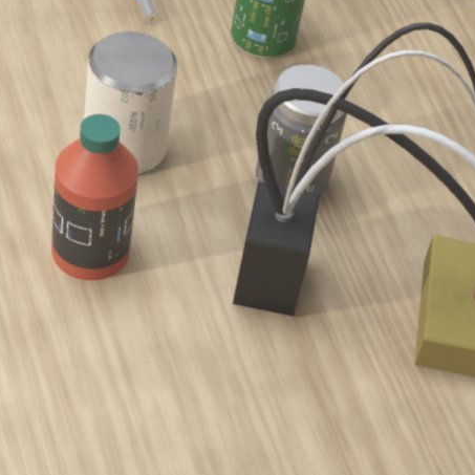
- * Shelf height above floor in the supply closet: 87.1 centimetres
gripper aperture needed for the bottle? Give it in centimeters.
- about 6.2 centimetres
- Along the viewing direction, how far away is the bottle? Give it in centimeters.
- about 104.3 centimetres
